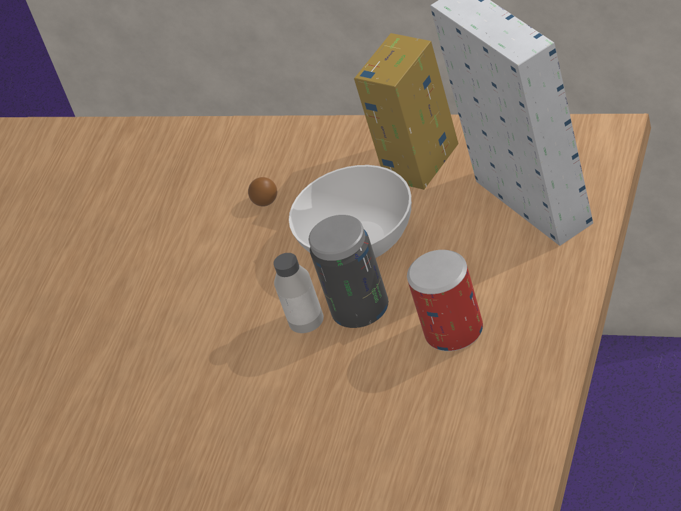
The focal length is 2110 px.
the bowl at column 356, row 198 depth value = 2.8 m
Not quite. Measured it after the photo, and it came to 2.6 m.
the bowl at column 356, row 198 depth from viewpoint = 2.6 m
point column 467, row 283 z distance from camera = 2.35 m
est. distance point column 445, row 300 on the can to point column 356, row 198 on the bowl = 0.3 m
